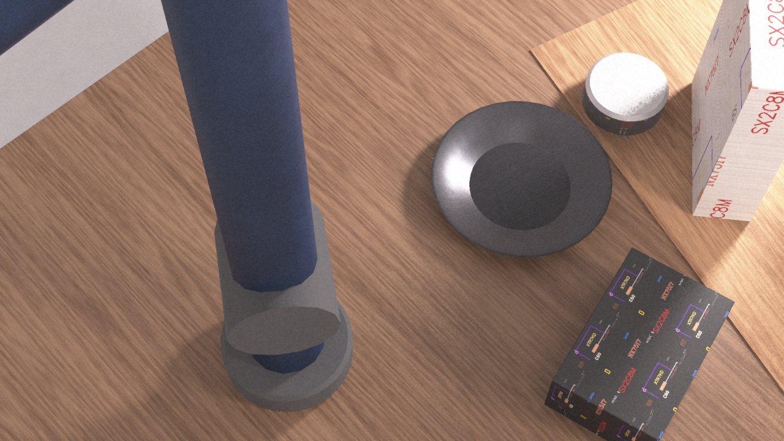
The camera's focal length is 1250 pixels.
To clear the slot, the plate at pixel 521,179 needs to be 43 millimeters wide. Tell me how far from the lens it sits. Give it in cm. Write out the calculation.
Actual span ≈ 17.8 cm
Edges: (431, 179), (611, 179)
Apparent span = 611 - 431 = 180 px
Depth = focal length · actual span / apparent span = 1250 · 17.8 / 180 = 123.6 cm
